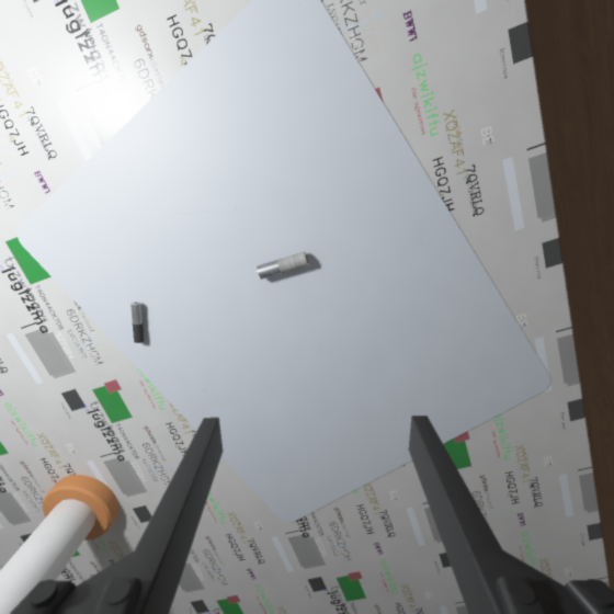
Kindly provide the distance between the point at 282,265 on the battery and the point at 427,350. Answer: 0.178 meters
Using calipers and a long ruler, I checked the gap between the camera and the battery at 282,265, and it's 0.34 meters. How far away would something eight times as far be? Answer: 2.72 meters
